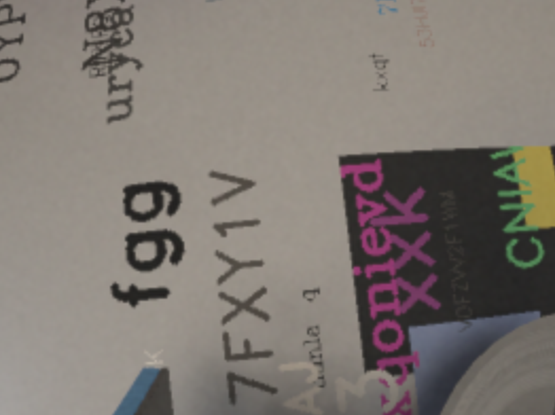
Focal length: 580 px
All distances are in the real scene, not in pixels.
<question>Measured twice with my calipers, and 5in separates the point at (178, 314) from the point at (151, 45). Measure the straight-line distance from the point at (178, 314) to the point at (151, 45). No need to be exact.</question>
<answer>5in.</answer>
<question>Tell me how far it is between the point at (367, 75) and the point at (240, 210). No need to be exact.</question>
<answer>3in.</answer>
